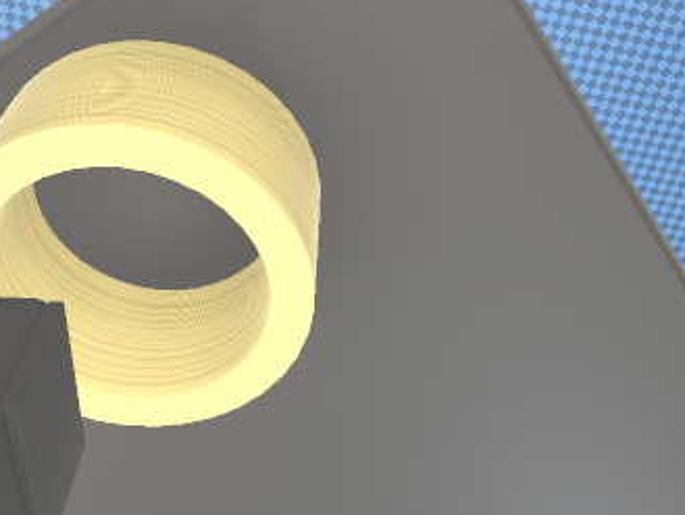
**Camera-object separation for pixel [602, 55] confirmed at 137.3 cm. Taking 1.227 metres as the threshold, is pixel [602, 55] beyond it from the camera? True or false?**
True

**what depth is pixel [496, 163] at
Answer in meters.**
0.368 metres

